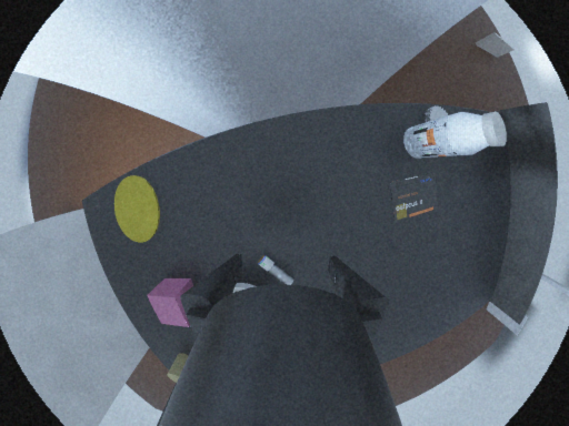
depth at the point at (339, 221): 22.9 cm.
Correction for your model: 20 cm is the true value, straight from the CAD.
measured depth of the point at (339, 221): 20 cm.
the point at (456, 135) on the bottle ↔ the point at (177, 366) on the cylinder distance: 48.1 cm.
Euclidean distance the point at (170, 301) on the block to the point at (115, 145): 143.8 cm.
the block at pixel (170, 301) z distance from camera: 17.3 cm.
